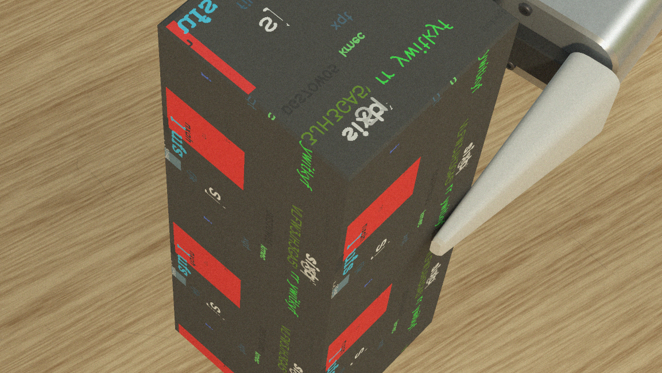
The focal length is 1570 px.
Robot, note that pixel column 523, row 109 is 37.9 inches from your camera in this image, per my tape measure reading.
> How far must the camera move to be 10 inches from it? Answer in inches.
27.9 inches.
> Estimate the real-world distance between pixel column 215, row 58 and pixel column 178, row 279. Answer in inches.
6.1 inches.
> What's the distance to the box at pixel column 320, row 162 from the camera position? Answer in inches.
15.8 inches.
